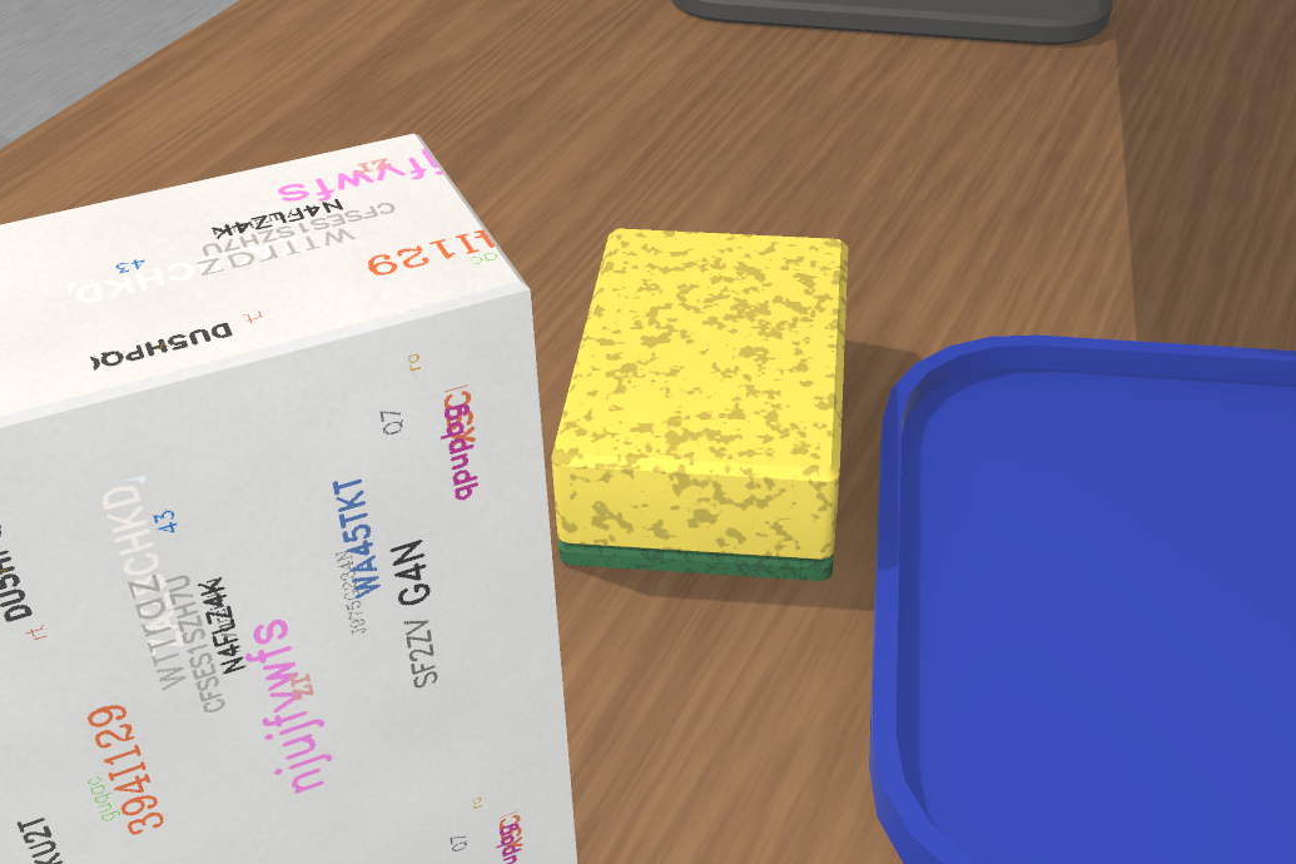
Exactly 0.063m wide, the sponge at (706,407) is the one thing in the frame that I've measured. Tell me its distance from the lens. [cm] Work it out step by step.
Physical span ~ 6.3 cm (from the question)
Endpoints: (568, 397), (840, 410)
Apparent span = sqrt((840 - 568)**2 + (410 - 397)**2) = 272 px
Focal length ~ 1580 px
Distance from the camera = focal length * physical span / apparent span = 1580 * 6.3 / 272 = 36.6 cm
